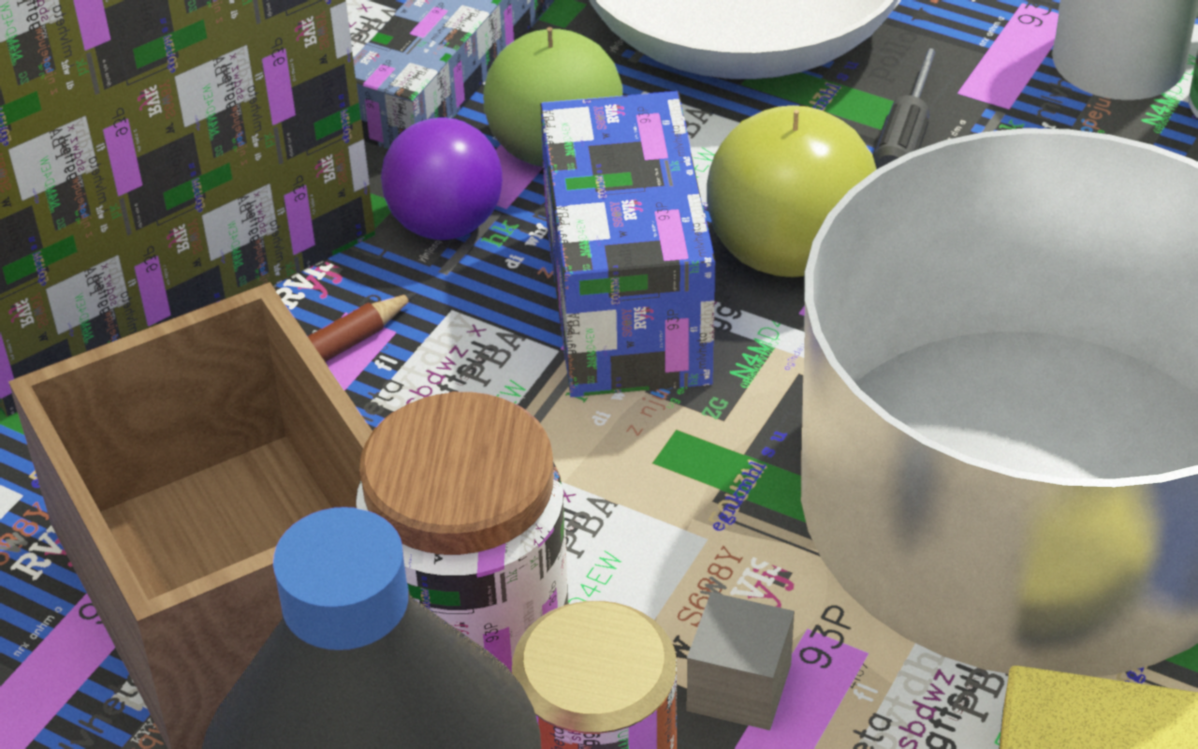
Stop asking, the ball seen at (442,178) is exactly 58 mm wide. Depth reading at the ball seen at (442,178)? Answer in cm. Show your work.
True size ~ 5.8 cm (given)
Edge pixels: (381, 178), (502, 178)
Size in pixels = 502 - 381 = 121 px
Focal length ~ 2250 px
Depth = focal length * true size / size in pixels = 2250 * 5.8 / 121 = 107.9 cm
